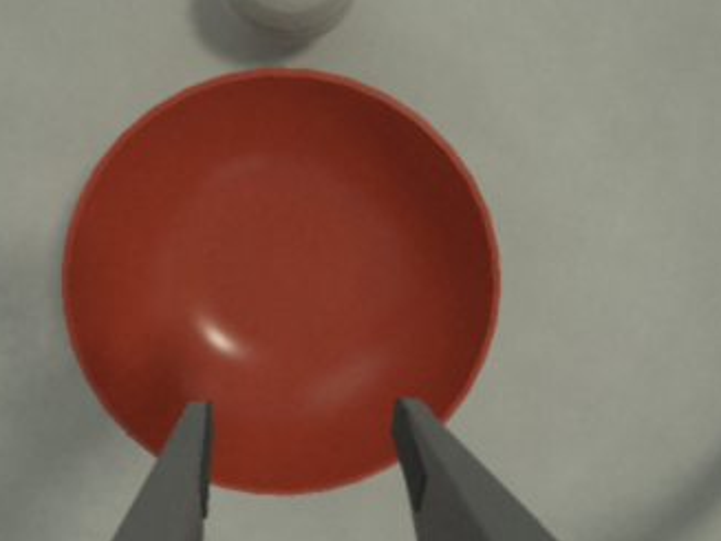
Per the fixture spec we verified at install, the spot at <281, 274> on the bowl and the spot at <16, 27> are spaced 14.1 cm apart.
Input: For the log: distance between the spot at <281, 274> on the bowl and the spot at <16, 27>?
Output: 14.1 cm.
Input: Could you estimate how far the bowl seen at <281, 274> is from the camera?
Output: 21.8 cm.
